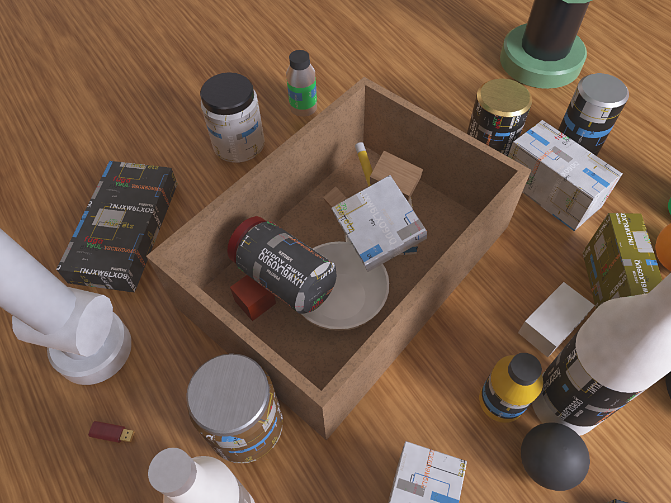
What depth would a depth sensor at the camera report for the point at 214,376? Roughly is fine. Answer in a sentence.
The range from the camera to the point at 214,376 is 55cm.
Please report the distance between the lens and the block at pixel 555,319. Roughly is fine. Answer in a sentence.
The z-distance from the camera to the block at pixel 555,319 is 67cm.
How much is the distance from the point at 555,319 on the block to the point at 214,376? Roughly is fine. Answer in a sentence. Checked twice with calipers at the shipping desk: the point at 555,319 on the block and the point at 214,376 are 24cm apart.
Between the point at 555,319 on the block and the point at 214,376, the distance is 24cm.
